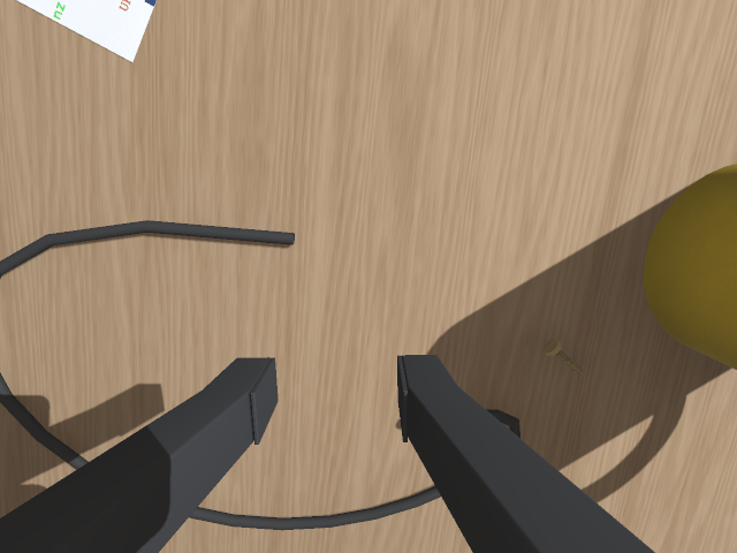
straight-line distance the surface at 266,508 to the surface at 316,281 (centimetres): 10.9
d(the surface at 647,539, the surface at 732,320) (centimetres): 12.8
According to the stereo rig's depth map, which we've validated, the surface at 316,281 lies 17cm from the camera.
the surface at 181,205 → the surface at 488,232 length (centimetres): 12.4
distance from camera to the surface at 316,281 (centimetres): 17
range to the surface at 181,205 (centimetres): 16.4
